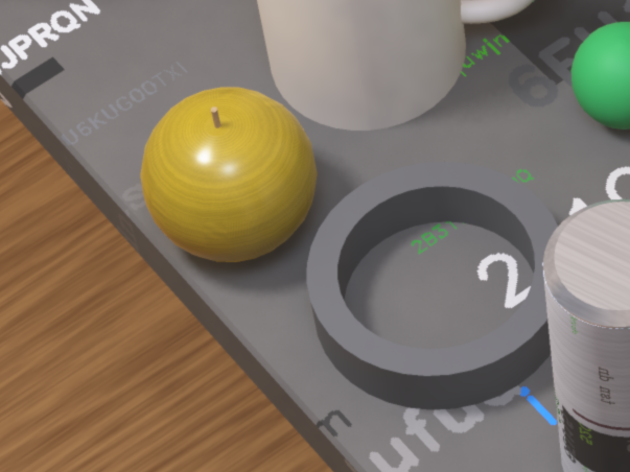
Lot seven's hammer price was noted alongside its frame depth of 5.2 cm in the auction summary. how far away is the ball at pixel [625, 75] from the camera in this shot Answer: 124 cm
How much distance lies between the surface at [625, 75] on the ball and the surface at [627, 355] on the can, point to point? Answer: 19.4 cm
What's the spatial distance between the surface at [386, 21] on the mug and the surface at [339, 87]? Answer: 4.4 cm
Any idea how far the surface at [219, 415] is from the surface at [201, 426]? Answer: 1.6 cm
